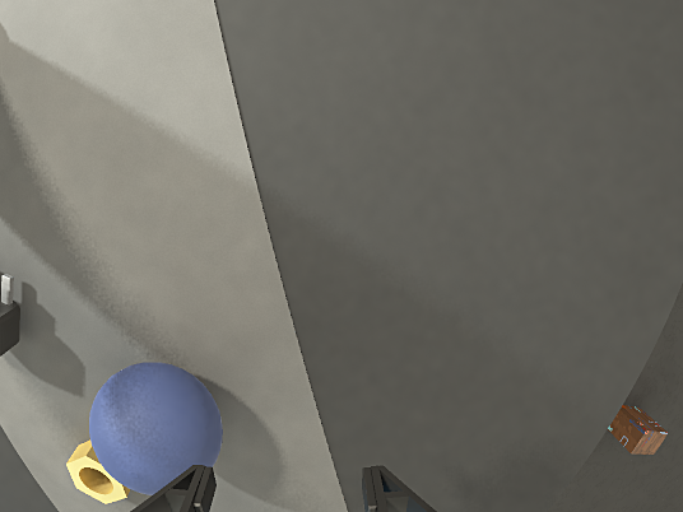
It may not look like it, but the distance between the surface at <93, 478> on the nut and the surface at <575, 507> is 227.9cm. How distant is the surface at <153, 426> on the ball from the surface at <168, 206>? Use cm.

9.9

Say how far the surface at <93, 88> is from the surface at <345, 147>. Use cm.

12.7

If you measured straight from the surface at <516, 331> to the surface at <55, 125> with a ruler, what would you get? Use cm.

27.1

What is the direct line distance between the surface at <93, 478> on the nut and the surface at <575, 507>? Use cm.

227.9

